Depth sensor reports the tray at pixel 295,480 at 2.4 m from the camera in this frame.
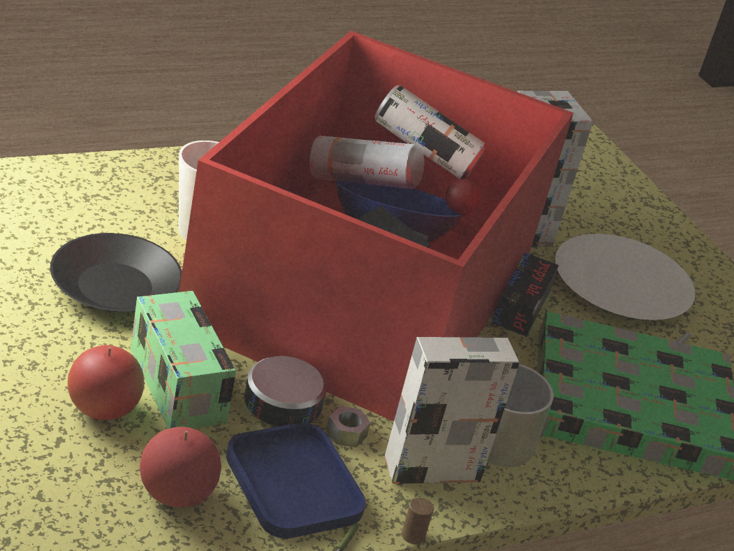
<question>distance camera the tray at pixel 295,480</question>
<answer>2.4 m</answer>
